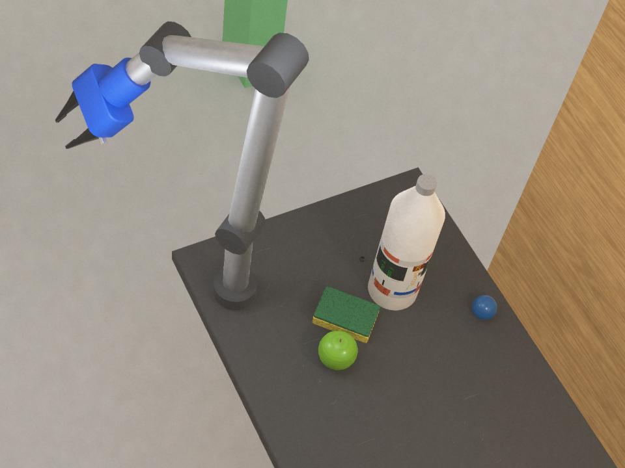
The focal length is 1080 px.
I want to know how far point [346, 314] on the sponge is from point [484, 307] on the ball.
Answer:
Roughly 0.8 feet
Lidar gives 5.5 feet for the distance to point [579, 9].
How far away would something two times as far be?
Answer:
11 feet
